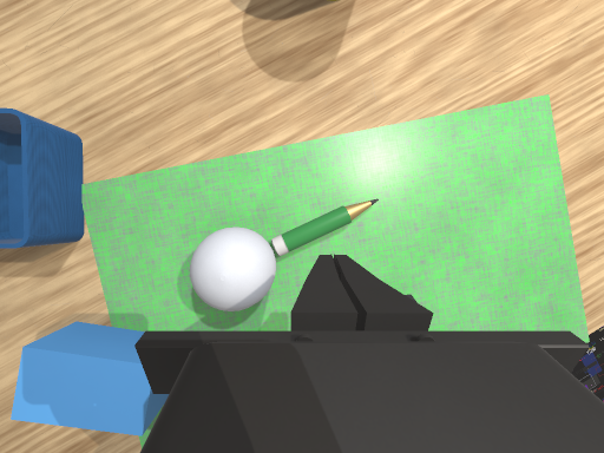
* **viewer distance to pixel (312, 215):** 0.22 m
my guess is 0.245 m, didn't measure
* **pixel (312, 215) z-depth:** 0.22 m
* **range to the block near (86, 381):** 0.171 m
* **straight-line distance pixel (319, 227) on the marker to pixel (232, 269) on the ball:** 0.085 m
